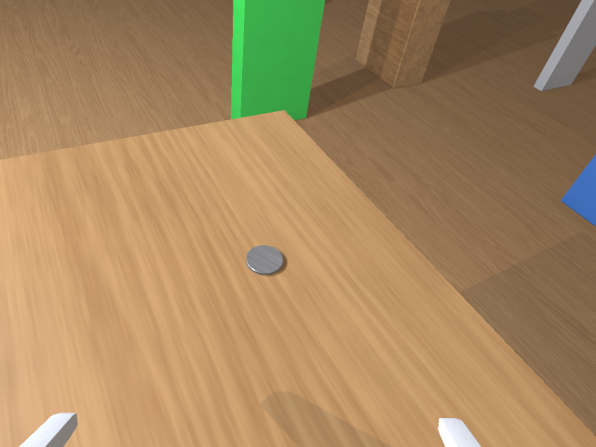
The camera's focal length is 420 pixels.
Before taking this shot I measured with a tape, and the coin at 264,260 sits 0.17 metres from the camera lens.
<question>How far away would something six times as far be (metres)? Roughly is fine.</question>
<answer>1.02 metres</answer>
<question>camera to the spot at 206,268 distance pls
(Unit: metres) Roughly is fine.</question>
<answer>0.17 metres</answer>
